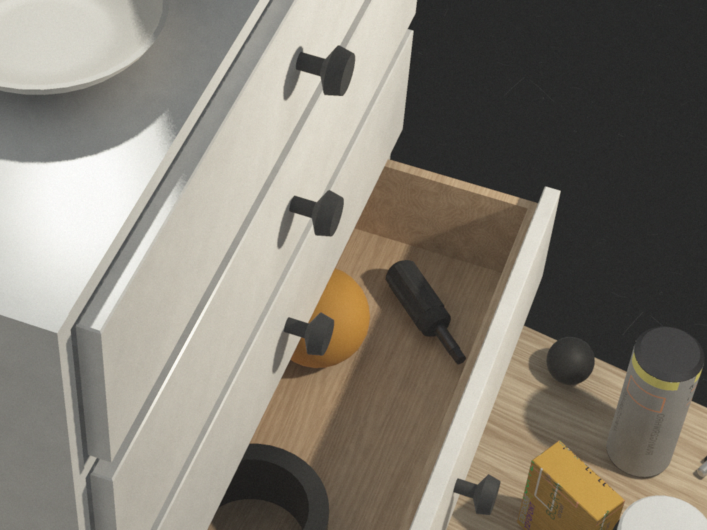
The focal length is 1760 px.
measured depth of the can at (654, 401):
1325mm
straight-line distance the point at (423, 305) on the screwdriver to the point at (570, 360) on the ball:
182mm
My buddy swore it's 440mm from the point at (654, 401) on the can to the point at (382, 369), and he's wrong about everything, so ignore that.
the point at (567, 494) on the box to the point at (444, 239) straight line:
221mm
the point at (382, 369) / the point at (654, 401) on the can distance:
209mm
